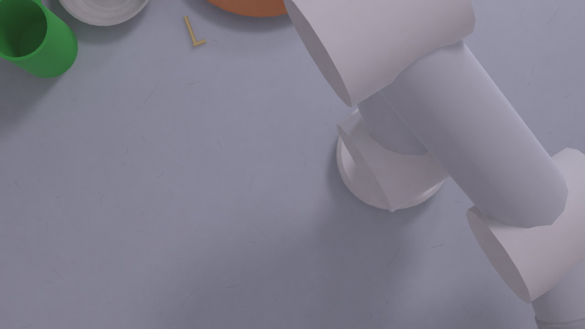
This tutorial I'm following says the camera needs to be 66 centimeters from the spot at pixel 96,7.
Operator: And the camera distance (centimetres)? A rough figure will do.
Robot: 86 centimeters
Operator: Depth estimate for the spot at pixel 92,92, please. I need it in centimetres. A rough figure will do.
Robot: 86 centimeters
